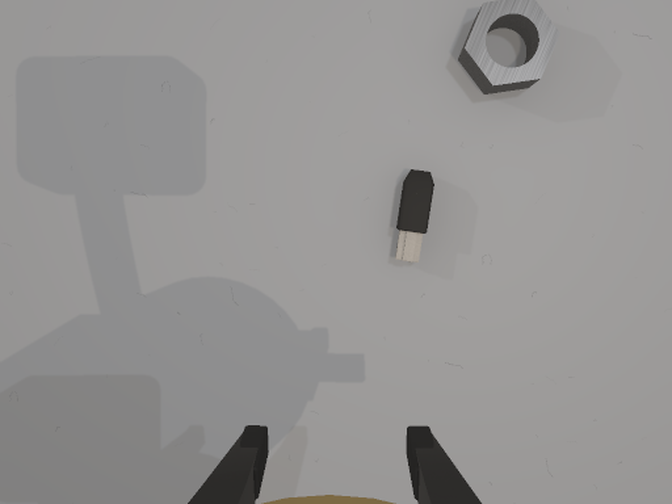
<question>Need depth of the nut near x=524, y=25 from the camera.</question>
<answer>Estimated at 26.6 centimetres.</answer>
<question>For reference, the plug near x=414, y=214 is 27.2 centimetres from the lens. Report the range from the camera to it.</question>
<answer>27.2 centimetres, going by the figure you gave.</answer>
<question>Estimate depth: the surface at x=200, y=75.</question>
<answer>That's 28.8 centimetres.</answer>
